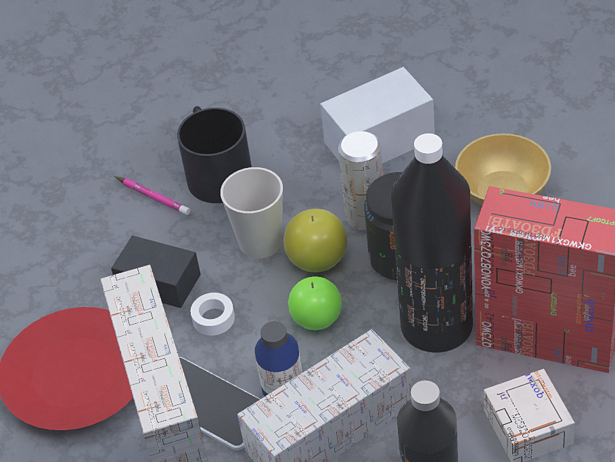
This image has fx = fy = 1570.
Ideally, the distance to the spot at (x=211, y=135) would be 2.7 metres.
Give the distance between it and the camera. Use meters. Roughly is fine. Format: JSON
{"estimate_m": 2.1}
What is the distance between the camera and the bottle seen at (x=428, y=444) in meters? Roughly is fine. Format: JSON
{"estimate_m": 1.7}
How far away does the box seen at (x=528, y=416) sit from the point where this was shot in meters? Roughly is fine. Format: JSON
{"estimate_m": 1.8}
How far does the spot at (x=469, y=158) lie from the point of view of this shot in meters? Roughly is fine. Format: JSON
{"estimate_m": 2}
